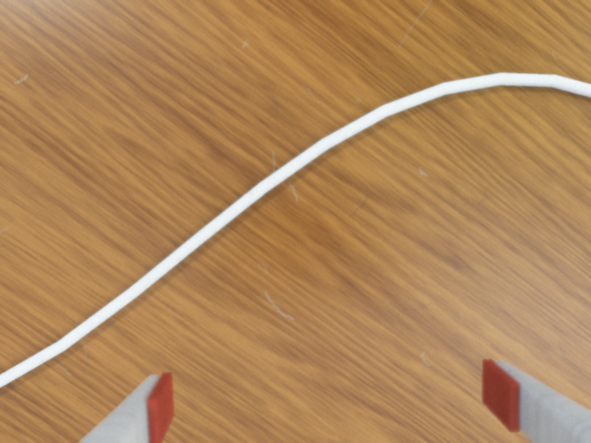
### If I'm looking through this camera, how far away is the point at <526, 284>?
169 mm

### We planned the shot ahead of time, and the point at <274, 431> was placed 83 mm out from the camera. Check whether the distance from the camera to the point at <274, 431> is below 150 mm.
Yes

